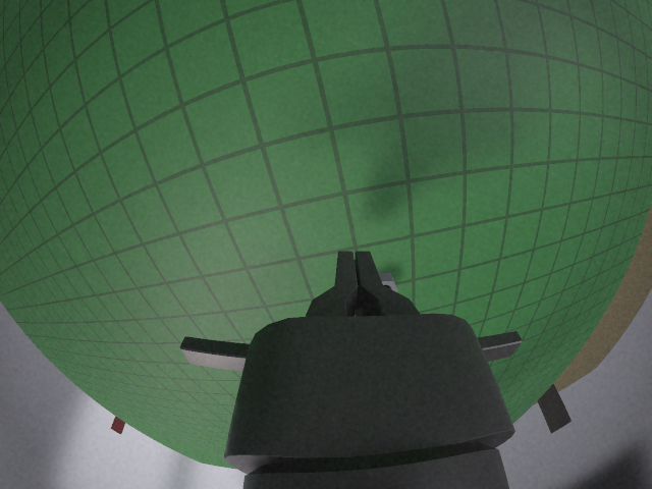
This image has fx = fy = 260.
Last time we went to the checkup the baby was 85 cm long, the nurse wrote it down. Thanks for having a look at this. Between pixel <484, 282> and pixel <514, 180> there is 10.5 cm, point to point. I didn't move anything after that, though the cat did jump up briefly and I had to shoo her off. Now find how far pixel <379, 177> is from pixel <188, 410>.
54 cm
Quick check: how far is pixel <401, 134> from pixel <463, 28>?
9.1 cm
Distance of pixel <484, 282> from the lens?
22.2 cm
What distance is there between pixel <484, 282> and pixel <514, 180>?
10.5 cm
